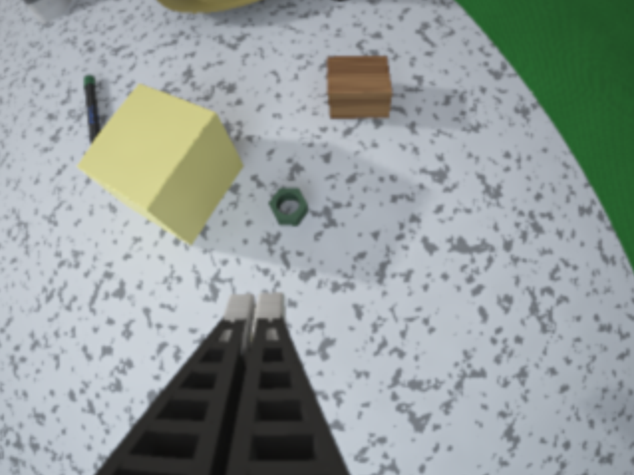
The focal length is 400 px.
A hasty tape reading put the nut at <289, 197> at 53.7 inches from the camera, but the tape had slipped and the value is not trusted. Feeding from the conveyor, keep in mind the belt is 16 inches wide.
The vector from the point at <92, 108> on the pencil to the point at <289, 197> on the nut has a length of 6.9 inches.
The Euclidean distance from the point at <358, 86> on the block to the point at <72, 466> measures 11.6 inches.
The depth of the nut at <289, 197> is 8.9 inches.
